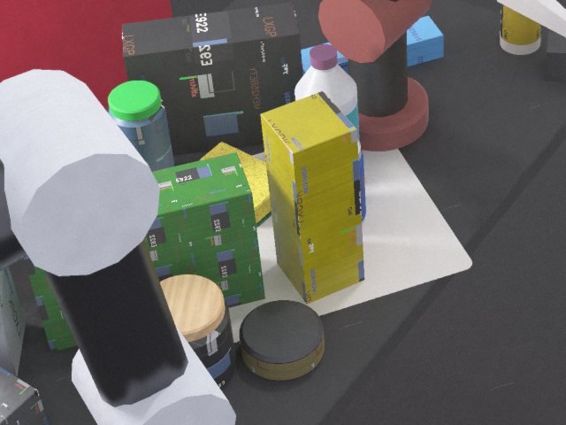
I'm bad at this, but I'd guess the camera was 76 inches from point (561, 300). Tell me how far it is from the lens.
100.7 inches
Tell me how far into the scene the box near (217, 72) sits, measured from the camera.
61.3 inches
